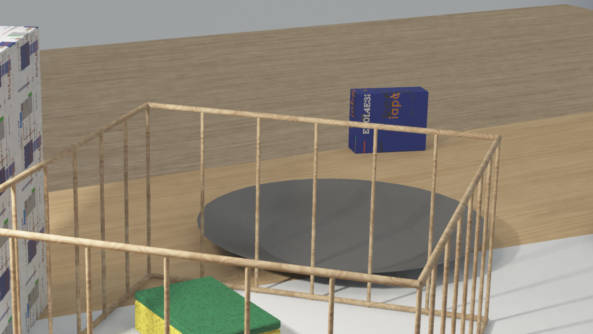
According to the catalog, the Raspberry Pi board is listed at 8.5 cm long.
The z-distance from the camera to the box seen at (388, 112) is 146.9 cm.
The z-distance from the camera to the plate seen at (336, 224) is 121.8 cm.
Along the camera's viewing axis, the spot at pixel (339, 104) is 473.7 cm out.
